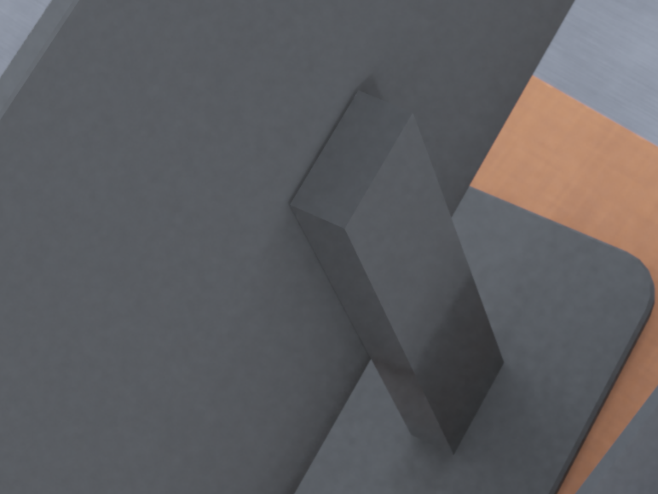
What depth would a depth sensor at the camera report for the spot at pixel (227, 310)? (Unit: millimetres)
768 millimeters

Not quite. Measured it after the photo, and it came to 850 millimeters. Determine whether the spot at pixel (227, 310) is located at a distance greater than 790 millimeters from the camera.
Yes

